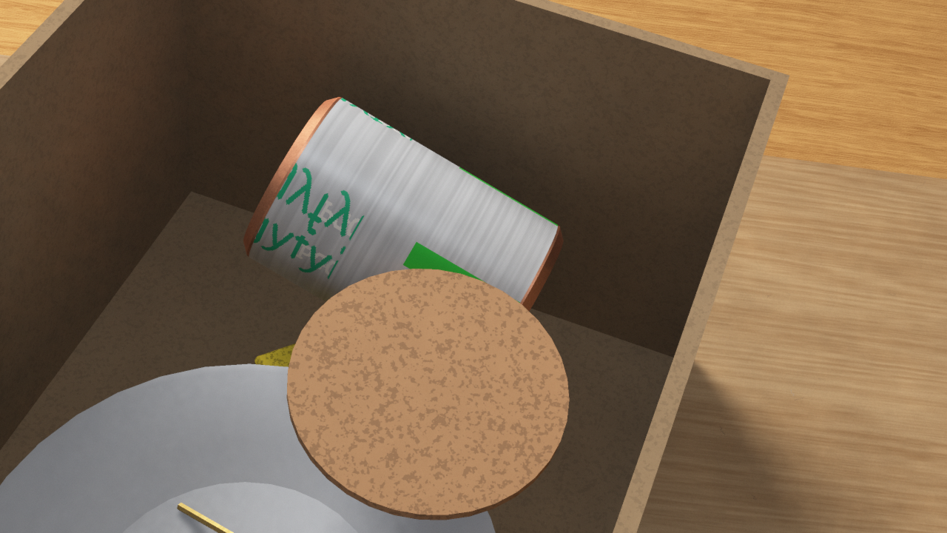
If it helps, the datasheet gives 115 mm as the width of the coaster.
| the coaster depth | 607 mm |
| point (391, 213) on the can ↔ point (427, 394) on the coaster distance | 86 mm |
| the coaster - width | 115 mm |
